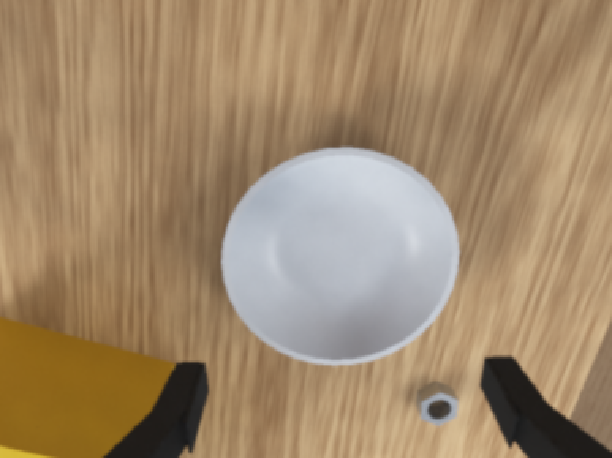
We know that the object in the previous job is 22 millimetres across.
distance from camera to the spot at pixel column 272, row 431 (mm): 271
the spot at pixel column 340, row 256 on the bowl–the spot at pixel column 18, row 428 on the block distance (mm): 149
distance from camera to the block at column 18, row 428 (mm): 189
